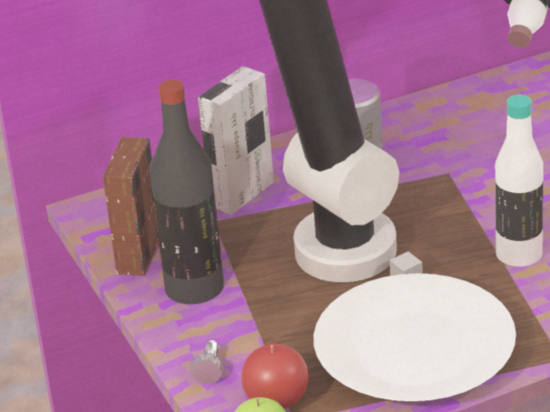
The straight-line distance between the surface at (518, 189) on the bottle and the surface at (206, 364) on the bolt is 0.45 meters.
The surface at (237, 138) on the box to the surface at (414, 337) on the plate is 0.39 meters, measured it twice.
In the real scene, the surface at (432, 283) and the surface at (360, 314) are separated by 0.1 meters, point to point.
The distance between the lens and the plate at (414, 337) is 2.4 meters.
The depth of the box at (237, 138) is 2.6 meters.
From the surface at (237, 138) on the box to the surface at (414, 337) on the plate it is 0.39 meters.
